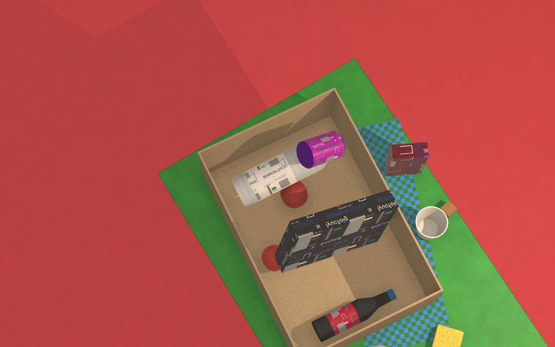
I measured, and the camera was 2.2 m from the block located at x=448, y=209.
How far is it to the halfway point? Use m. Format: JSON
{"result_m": 1.1}

